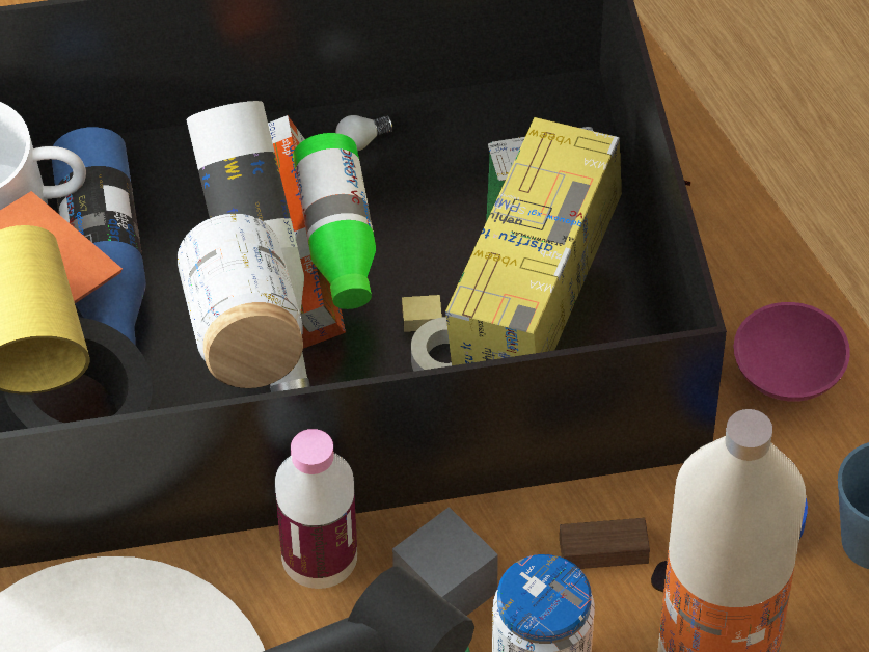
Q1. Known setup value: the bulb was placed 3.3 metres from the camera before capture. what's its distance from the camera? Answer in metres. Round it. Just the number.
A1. 3.3

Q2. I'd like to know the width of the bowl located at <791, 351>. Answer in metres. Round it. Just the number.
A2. 0.1

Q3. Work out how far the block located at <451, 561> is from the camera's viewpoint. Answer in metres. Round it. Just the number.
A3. 3

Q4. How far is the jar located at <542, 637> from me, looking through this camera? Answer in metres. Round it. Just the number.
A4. 2.8

